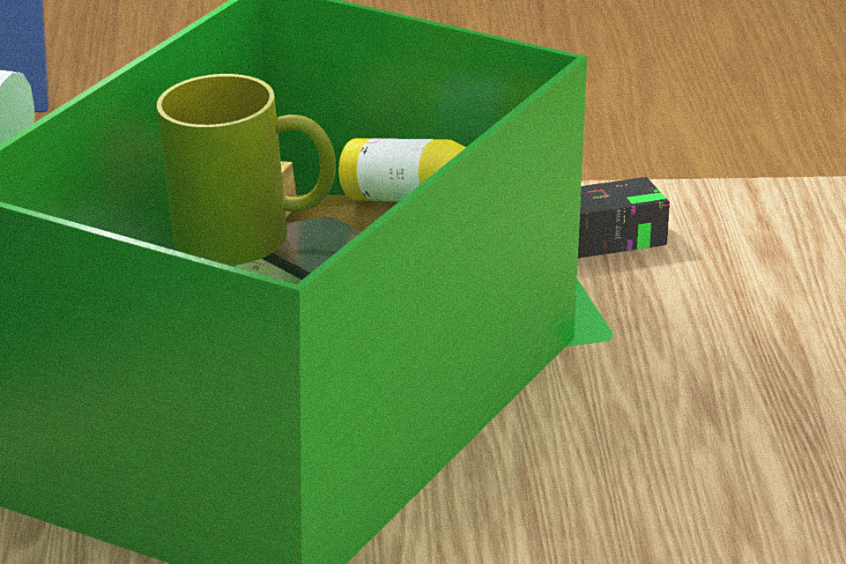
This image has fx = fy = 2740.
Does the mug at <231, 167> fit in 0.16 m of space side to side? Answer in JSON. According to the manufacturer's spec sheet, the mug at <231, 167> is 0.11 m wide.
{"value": true}
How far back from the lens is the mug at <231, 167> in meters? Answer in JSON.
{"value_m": 1.76}
